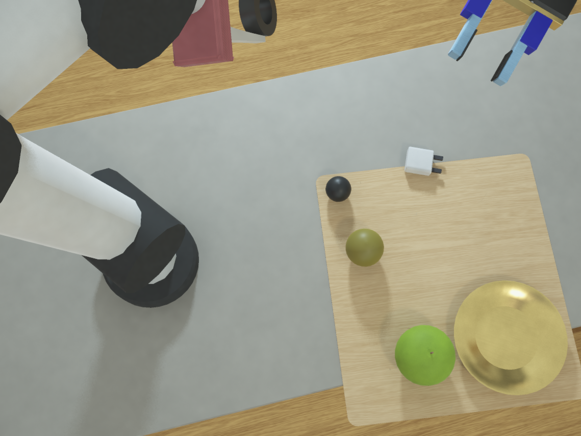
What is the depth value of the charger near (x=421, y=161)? 0.947 metres.
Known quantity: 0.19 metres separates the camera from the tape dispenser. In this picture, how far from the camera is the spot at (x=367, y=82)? 1.012 metres.
